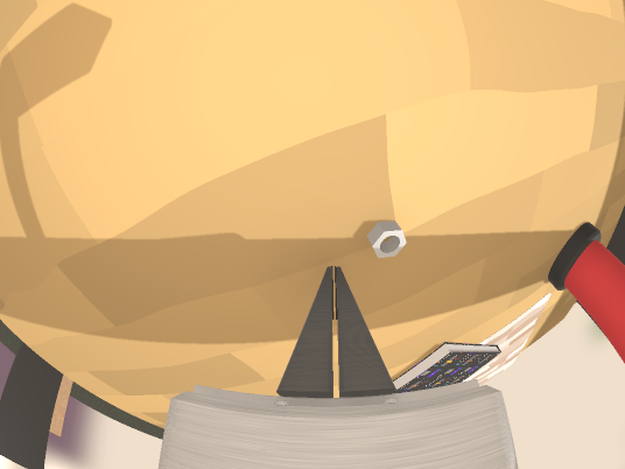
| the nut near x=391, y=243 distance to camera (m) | 0.128 |
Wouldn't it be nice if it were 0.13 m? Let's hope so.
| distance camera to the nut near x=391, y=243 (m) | 0.128 |
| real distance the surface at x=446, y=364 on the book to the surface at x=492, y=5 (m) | 0.307 |
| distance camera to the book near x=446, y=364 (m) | 0.235 |
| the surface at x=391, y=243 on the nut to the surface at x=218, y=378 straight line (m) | 0.185 |
